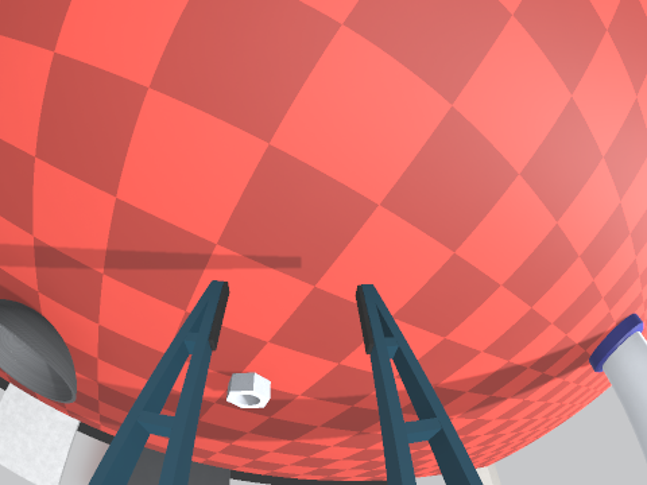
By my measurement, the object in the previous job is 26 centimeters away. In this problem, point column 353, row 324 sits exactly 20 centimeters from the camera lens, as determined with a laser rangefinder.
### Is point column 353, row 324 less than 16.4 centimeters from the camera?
no

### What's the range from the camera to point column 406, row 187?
That's 14.6 centimeters.

